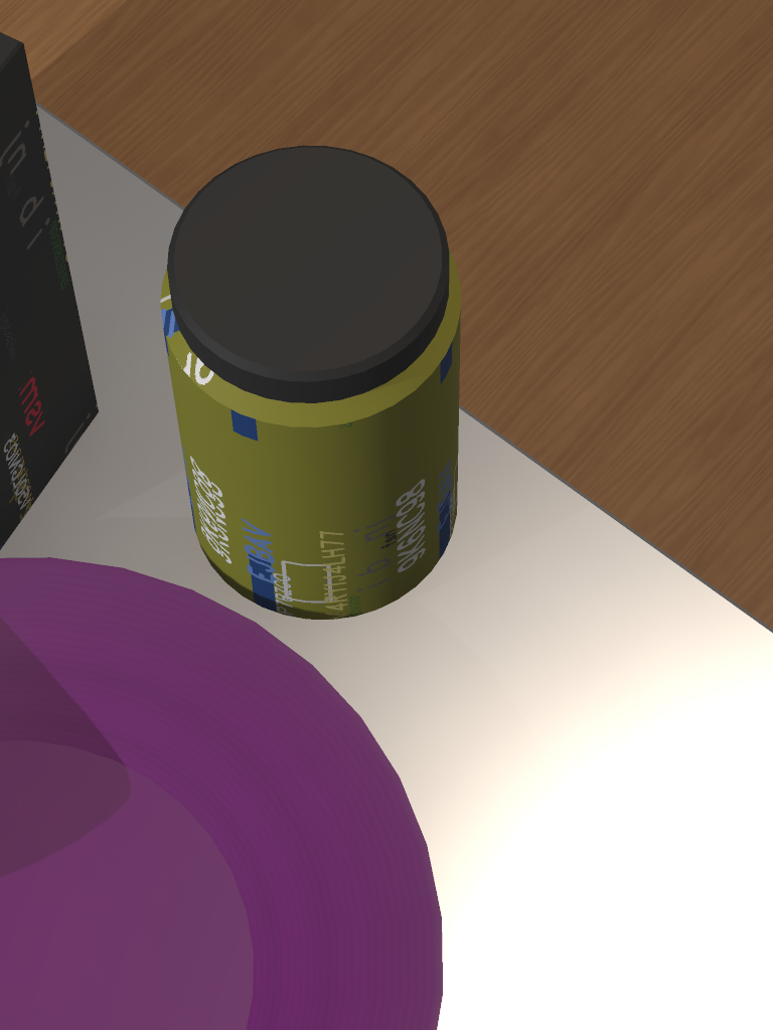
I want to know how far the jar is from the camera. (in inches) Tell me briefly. Measured from the camera, the jar is 28.9 inches away.
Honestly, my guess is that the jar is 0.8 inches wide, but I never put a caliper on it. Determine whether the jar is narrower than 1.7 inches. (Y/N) N
